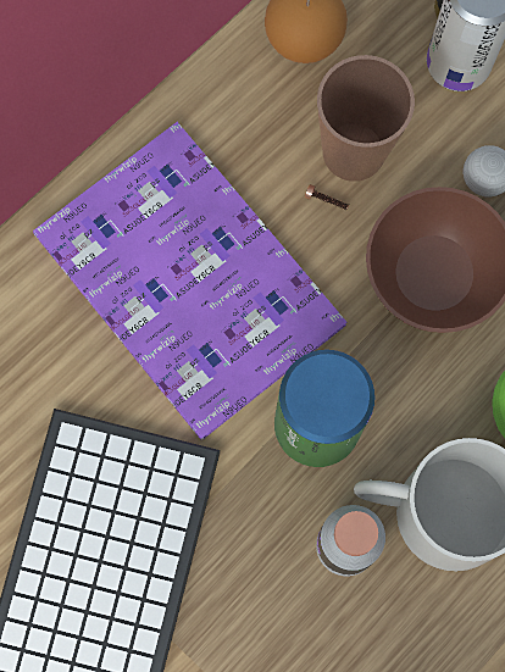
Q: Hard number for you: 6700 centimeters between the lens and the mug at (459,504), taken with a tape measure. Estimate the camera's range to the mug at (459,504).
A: That 6700 centimeters doesn't fit this picture. I'd estimate 117.9 centimeters.
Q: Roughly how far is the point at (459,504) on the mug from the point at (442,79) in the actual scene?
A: 33.6 centimeters.
